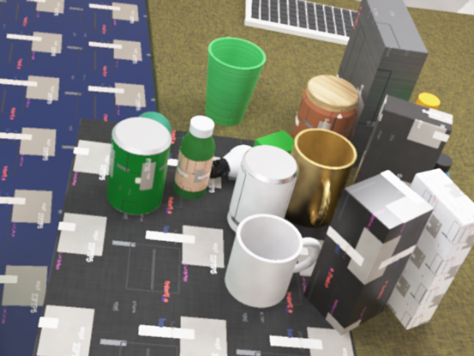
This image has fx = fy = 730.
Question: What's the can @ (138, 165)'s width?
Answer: About 7.1 centimetres.

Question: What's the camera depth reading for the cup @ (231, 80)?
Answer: About 107.7 centimetres from the camera.

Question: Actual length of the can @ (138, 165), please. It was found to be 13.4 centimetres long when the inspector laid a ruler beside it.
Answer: 13.4 centimetres.

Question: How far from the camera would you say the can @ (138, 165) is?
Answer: It's 95.5 centimetres away.

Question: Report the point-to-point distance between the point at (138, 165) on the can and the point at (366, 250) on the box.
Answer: I get 32 centimetres.

